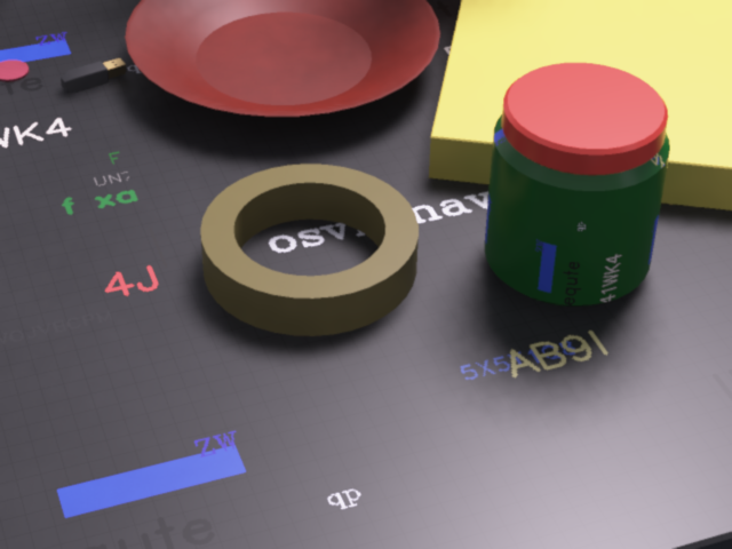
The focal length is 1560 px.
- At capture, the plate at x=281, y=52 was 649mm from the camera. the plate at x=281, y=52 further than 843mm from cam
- nope
